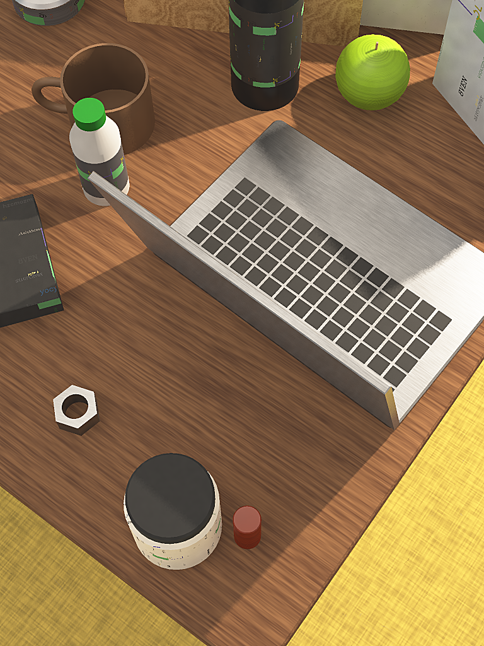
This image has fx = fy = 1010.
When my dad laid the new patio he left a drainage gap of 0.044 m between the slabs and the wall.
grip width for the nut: 0.039 m
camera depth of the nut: 0.956 m
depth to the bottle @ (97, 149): 0.981 m
